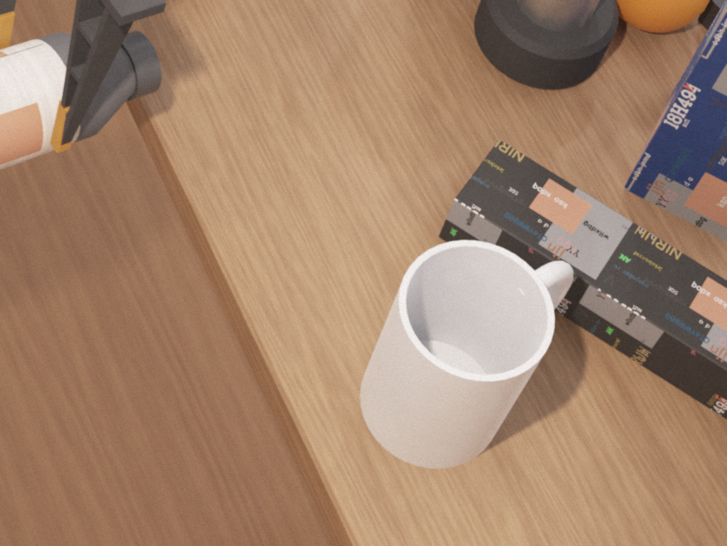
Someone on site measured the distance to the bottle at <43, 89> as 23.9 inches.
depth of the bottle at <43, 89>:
23.9 inches
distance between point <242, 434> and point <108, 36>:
33.6 inches
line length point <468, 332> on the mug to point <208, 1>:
8.6 inches
